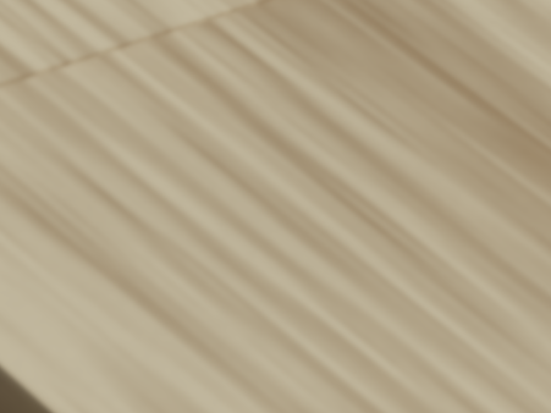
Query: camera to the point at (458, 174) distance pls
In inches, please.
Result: Along the camera's viewing axis, the point at (458, 174) is 14.1 in out.
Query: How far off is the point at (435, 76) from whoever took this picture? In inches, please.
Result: The distance from the camera to the point at (435, 76) is 14.6 in.
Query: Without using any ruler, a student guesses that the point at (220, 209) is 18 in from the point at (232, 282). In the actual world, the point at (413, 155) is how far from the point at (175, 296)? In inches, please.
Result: Going straight from the point at (413, 155) to the point at (175, 296) covers 1.3 in.
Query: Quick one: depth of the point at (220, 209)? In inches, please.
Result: The point at (220, 209) has a depth from the camera of 13.7 in.
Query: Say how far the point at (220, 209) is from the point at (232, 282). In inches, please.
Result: In the real scene, the point at (220, 209) and the point at (232, 282) are separated by 0.4 in, point to point.
